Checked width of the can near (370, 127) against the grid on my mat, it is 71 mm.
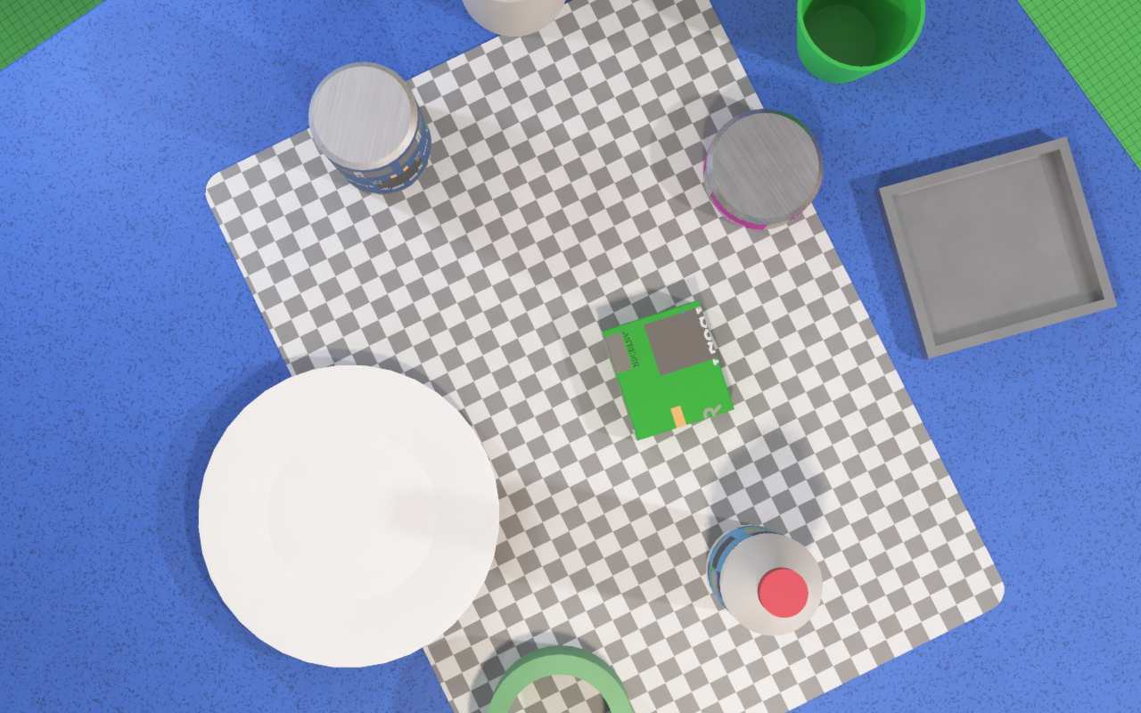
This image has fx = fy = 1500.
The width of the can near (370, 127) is 71 mm.
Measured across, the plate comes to 217 mm.
